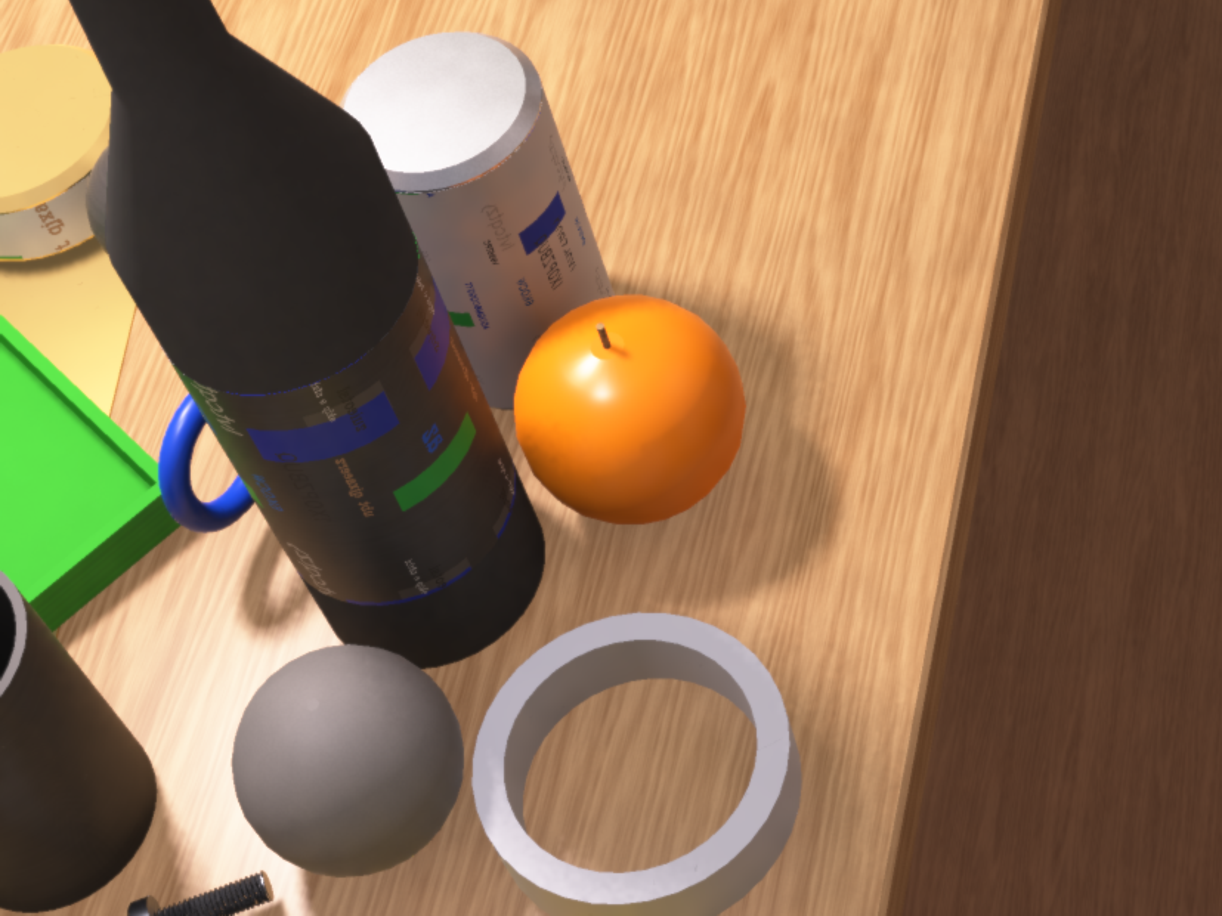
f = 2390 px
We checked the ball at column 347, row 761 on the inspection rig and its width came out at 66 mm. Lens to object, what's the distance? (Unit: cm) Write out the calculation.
Physical span = 6.6 cm, as given
Edge pixels: (264, 843), (430, 677)
Apparent span = √((430 − 264)² + (843 − 677)²) = 235 px
Depth = focal length × physical span / apparent span = 2390 × 6.6 / 235 = 67.1 cm
